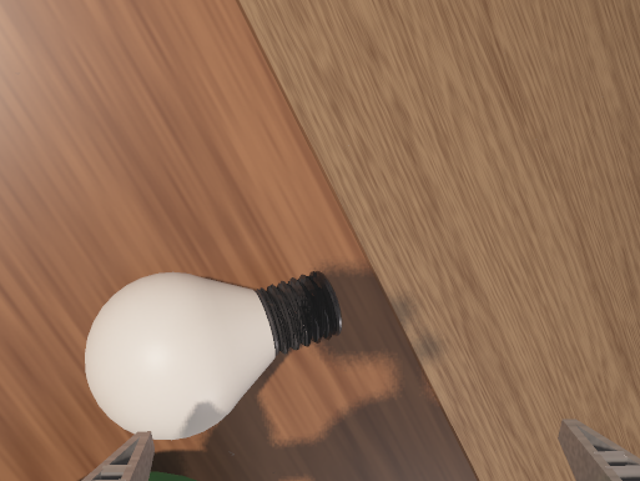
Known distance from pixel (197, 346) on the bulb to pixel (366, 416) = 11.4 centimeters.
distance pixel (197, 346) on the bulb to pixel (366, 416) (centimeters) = 11.4
